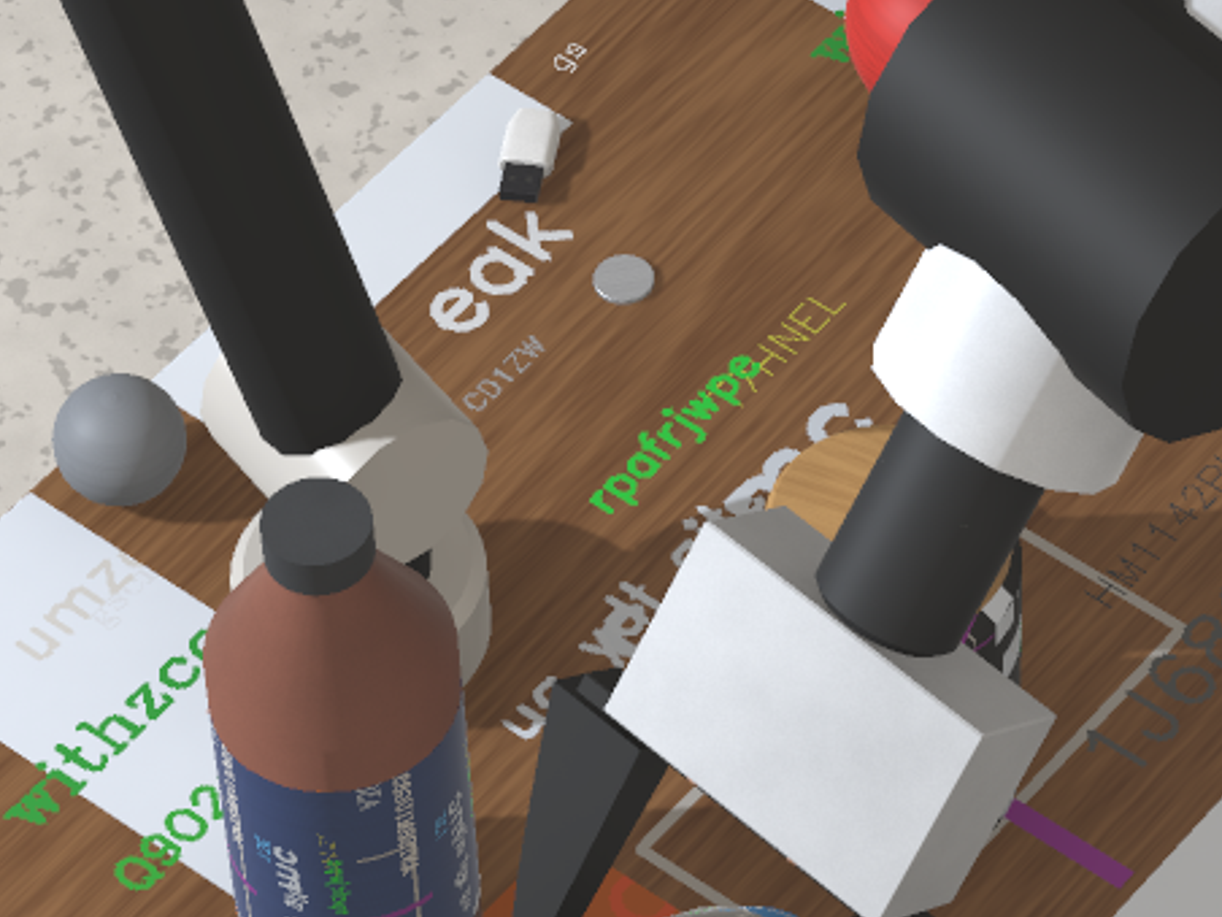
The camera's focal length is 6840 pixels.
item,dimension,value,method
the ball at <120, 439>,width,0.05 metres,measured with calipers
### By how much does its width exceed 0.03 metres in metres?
0.02 metres

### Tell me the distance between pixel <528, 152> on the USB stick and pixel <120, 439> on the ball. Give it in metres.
approximately 0.23 metres

